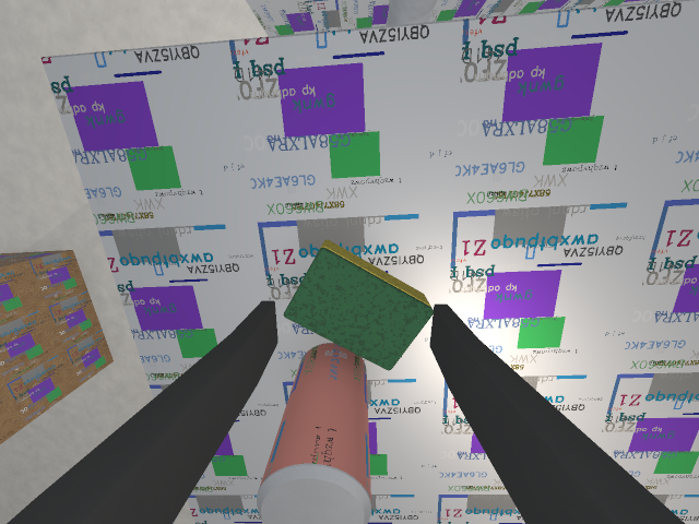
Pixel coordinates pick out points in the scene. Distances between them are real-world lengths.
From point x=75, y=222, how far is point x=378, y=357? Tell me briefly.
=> Straight-line distance, point x=75, y=222 to point x=378, y=357: 1.486m.
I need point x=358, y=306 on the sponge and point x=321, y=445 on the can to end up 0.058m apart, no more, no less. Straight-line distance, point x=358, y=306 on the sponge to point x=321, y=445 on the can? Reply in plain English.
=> Straight-line distance, point x=358, y=306 on the sponge to point x=321, y=445 on the can: 0.093m.
